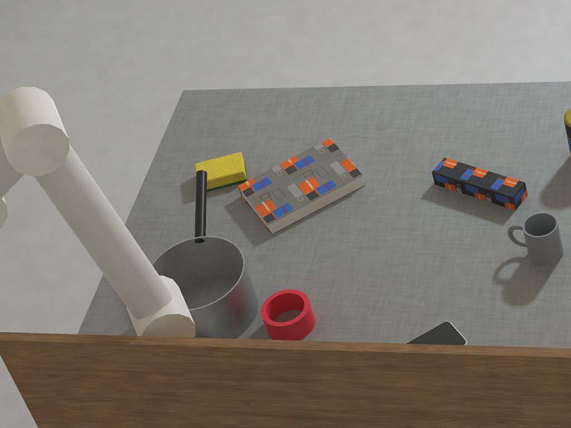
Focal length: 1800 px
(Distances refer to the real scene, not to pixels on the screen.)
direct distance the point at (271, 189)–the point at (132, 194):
5 feet
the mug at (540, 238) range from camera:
11 feet
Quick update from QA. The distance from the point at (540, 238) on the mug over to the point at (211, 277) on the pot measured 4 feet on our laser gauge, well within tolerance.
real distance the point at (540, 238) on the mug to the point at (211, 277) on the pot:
4 feet
